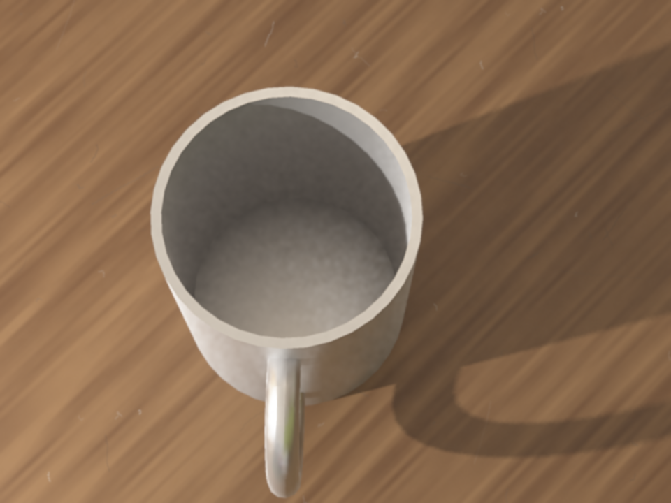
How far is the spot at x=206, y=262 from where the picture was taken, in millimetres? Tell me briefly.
The camera is separated from the spot at x=206, y=262 by 535 millimeters.
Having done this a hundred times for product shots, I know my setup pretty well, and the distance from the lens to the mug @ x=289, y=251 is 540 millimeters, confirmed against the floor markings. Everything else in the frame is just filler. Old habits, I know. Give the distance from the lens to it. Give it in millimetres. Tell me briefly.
The z-distance from the camera to the mug @ x=289, y=251 is 540 millimeters.
